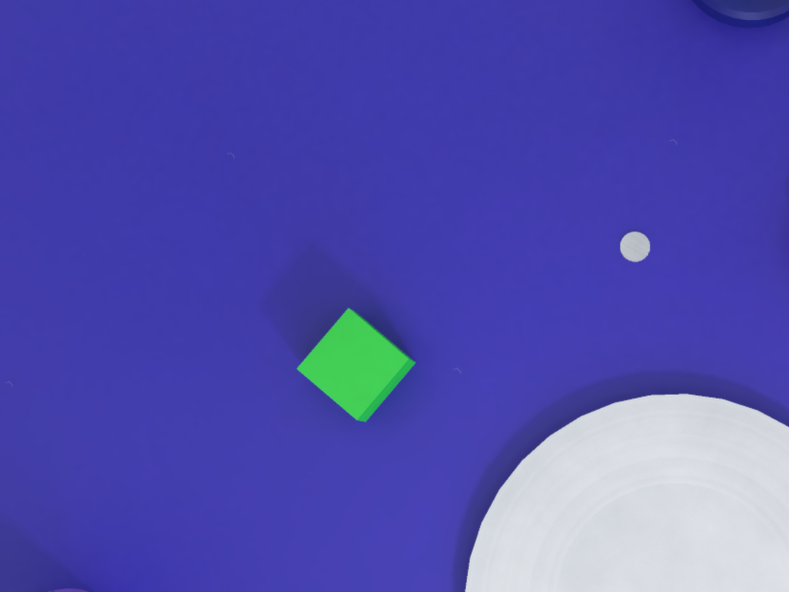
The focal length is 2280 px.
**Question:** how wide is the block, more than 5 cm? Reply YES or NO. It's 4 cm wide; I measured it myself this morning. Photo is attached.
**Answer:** NO

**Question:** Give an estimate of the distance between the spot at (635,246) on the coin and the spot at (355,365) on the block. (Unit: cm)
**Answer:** 15 cm

